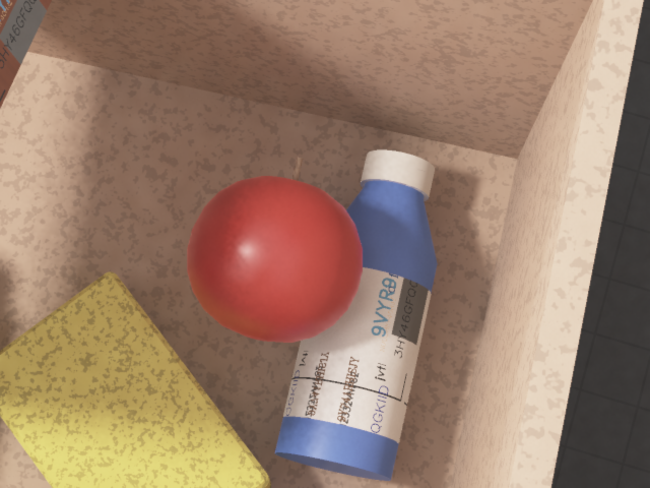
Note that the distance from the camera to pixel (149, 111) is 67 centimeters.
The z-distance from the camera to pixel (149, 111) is 67 centimeters.
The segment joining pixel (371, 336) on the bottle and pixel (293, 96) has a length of 11.9 centimeters.
